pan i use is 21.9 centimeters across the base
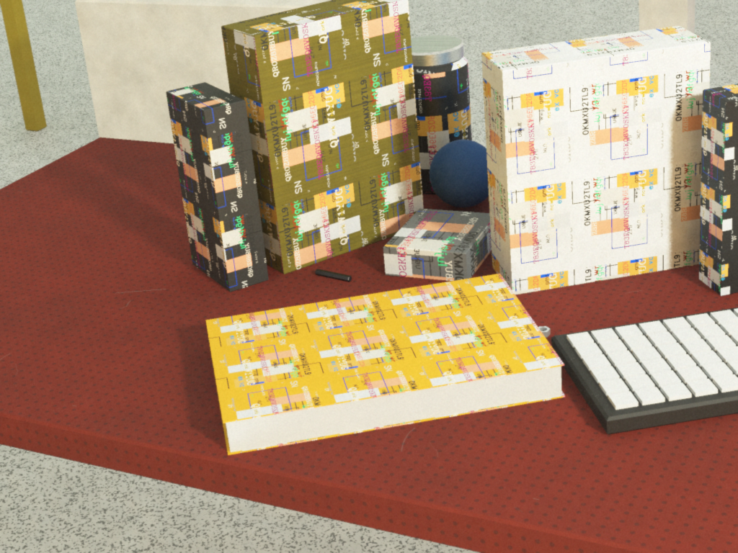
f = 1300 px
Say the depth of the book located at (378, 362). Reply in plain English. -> The z-distance from the camera to the book located at (378, 362) is 95.4 centimeters.
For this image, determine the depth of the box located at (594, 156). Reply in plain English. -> Measured from the camera, the box located at (594, 156) is 106.3 centimeters away.
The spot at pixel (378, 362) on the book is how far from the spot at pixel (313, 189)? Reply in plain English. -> Going straight from the spot at pixel (378, 362) on the book to the spot at pixel (313, 189) covers 26.3 centimeters.
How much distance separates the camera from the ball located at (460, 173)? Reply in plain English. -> The distance from the camera to the ball located at (460, 173) is 124.9 centimeters.
